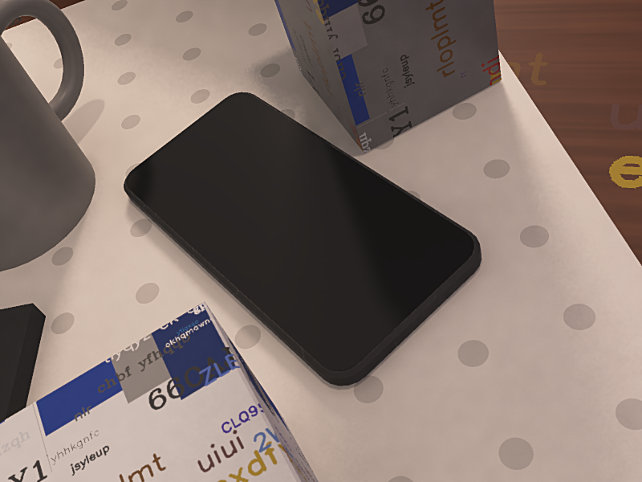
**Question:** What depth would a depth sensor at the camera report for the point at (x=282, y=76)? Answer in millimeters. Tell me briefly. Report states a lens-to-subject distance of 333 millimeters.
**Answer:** Depth: 333 millimeters.

